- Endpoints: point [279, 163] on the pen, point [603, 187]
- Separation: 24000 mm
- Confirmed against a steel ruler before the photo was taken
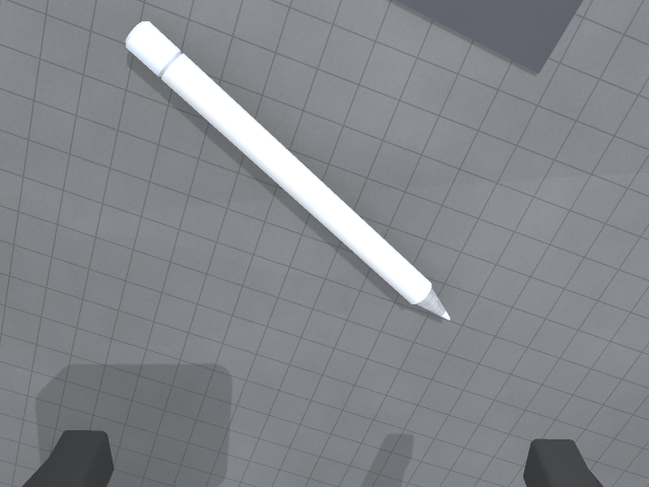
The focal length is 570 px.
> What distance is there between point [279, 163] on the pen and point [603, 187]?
About 99 mm, going by the photo. Is 24000 mm a typo?
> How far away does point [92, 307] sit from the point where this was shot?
198 mm
